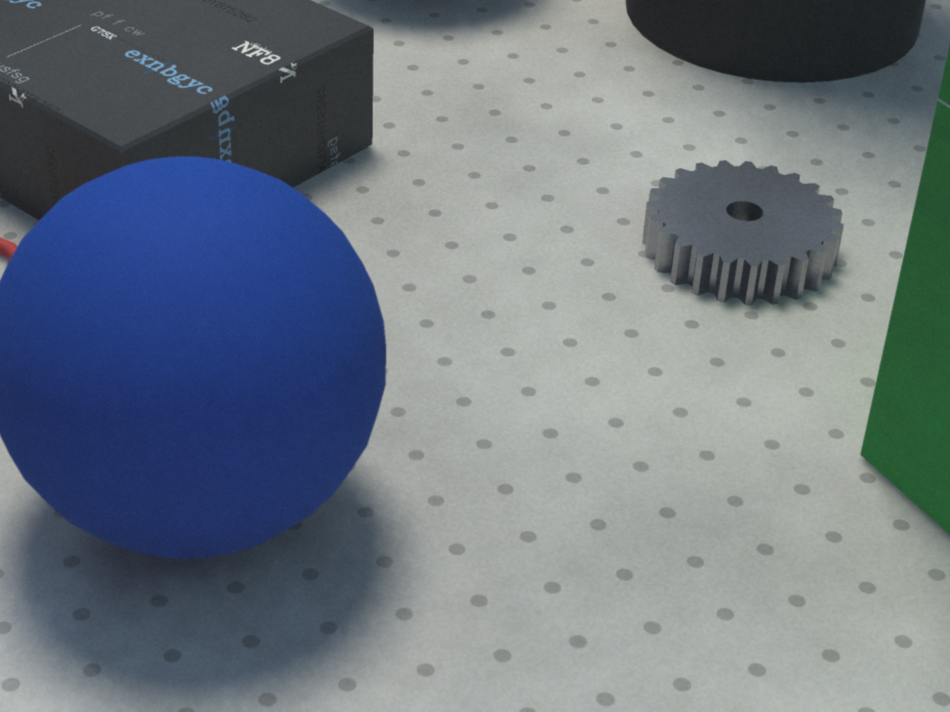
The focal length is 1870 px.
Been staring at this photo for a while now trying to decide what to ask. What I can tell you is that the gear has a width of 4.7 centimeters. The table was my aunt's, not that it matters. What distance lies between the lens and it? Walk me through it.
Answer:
Actual size ≈ 4.7 cm, as given
Endpoints: (644, 220), (840, 244)
Size in pixels = sqrt((840 - 644)^2 + (244 - 220)^2) = 197 px
Depth = focal length * actual size / size in pixels = 1870 * 4.7 / 197 = 44.6 cm
